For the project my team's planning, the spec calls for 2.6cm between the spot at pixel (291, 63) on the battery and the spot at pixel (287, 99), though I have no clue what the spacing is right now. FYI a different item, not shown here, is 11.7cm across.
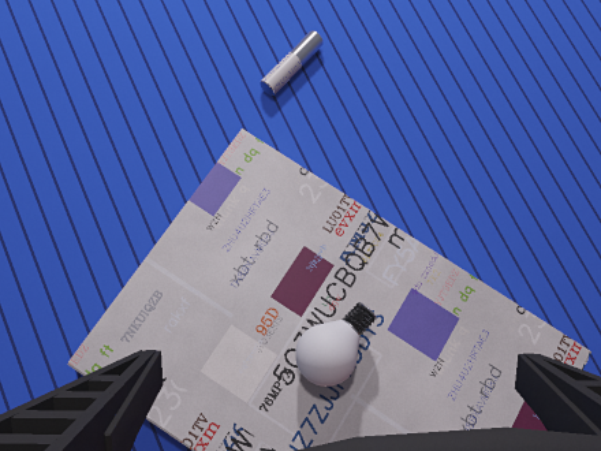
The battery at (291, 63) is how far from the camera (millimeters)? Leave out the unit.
296
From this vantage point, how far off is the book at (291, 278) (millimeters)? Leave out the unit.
254
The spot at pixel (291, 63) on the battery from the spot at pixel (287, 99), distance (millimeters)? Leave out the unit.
19
